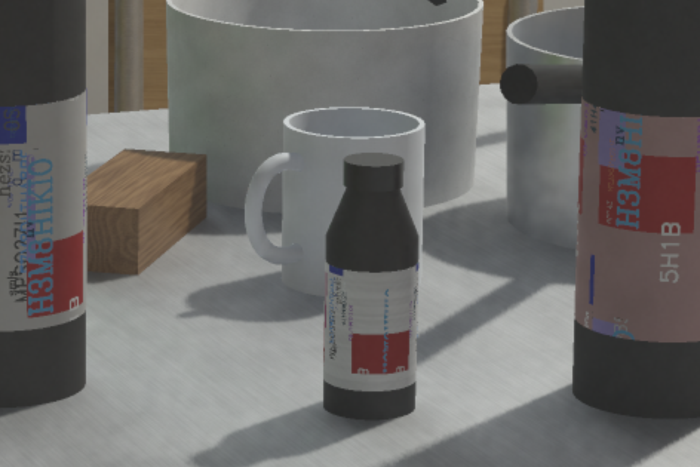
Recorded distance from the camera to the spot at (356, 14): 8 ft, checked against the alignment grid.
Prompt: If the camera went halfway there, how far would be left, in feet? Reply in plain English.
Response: It works out to 4 ft.

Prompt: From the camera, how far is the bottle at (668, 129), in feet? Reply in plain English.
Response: 6 ft from the camera.

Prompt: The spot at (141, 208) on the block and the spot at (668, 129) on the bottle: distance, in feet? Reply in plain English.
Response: Straight line: 1.3 ft.

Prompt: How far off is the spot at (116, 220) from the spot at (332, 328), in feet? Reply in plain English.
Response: Straight line: 1 ft.

